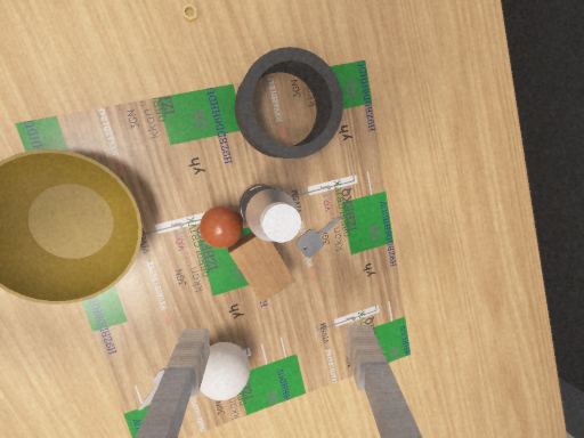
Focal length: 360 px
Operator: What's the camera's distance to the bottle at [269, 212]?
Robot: approx. 274 mm
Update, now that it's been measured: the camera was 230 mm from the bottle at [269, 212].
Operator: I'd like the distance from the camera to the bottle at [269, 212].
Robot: 230 mm
